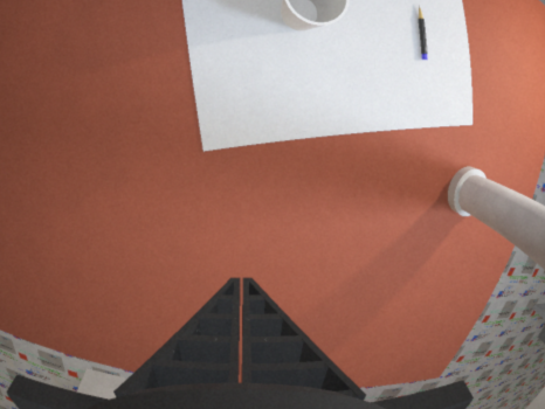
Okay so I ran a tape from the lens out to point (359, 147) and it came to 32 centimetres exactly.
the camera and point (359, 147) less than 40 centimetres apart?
Yes.

